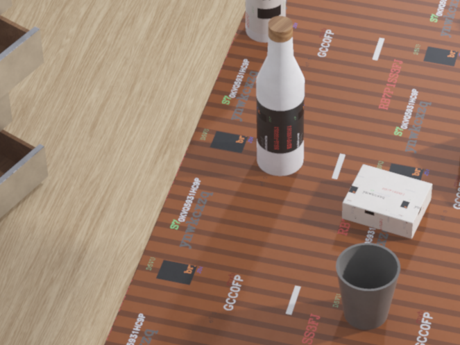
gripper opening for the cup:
0.06m.
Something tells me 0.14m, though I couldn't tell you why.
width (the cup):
0.06m.
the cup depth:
2.29m.
